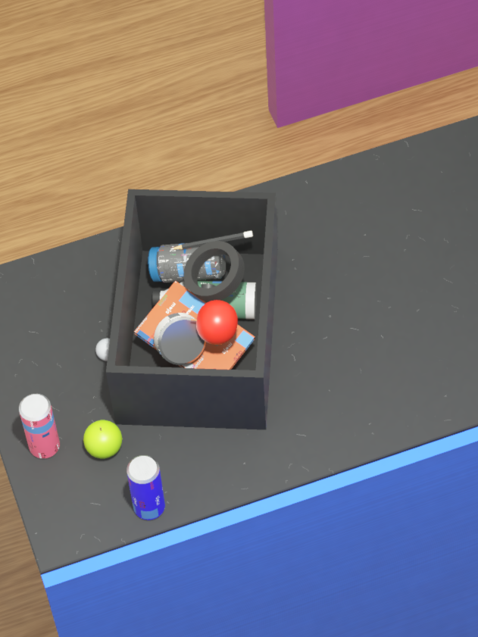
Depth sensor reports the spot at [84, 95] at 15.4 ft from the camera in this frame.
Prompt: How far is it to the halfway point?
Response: 7.7 ft.

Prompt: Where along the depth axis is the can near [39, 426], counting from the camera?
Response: 10.2 ft.

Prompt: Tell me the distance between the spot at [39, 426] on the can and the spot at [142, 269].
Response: 1.4 ft.

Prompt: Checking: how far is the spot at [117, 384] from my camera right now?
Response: 10.2 ft.

